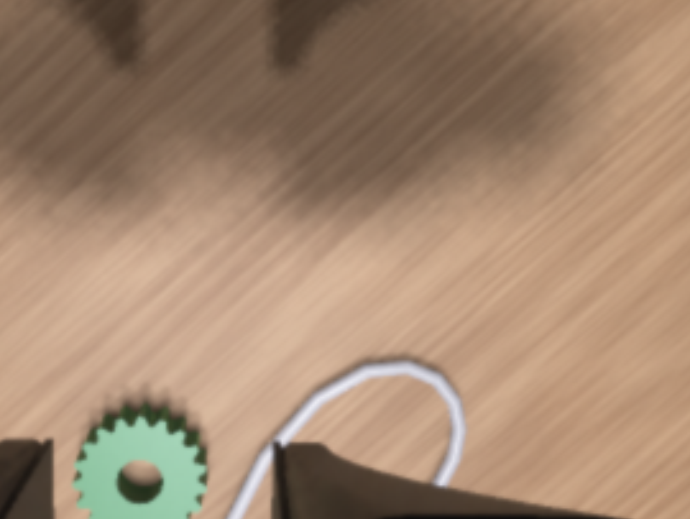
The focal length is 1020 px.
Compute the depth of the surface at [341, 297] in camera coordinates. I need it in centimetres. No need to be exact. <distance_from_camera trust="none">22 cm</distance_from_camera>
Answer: About 27 cm
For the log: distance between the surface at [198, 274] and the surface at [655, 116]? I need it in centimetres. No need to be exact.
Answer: About 12 cm
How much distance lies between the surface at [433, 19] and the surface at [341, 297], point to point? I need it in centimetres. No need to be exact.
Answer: About 7 cm
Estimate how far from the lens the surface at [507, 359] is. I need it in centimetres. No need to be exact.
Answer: About 27 cm
